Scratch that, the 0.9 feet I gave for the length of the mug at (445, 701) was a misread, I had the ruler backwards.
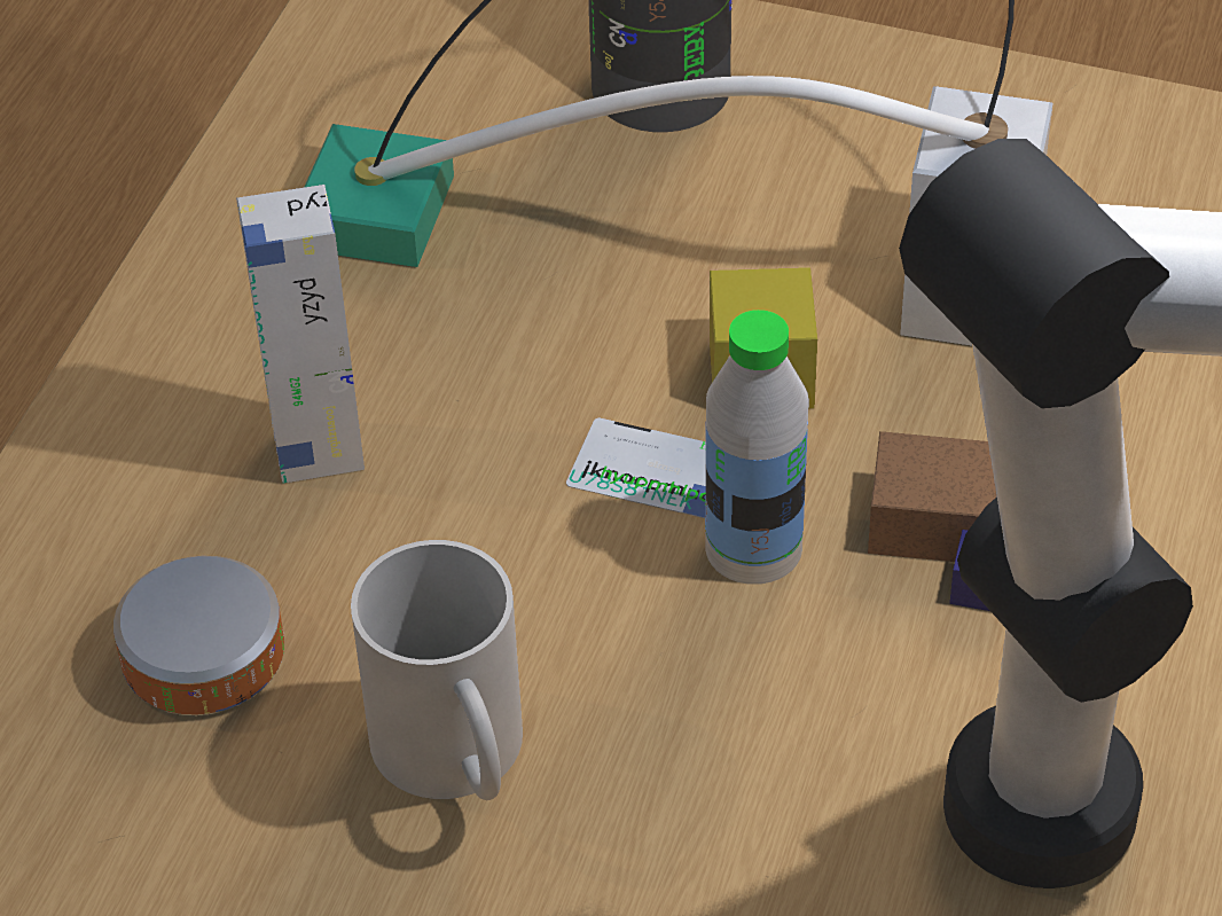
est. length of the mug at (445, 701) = 0.4 feet
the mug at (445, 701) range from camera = 4.6 feet
